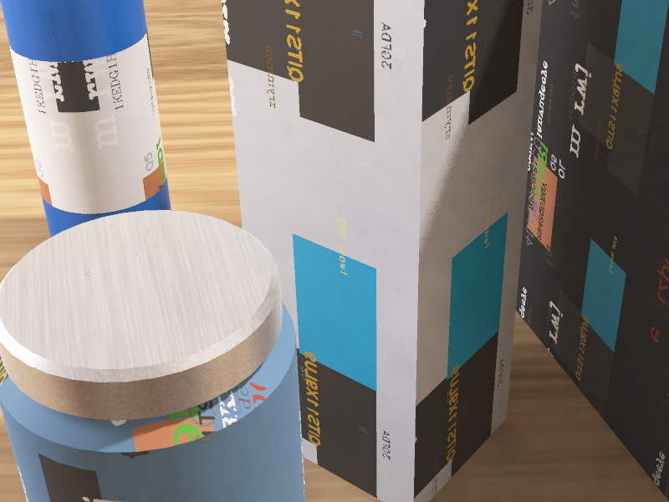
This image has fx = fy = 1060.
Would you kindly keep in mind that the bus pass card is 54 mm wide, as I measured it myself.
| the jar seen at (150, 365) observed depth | 230 mm. |
